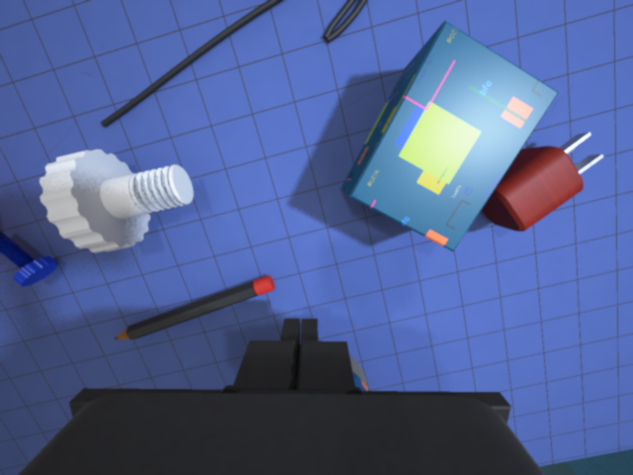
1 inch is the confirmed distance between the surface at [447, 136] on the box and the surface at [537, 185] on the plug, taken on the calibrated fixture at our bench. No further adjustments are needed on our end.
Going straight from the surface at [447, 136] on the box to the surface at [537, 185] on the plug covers 1 inch.
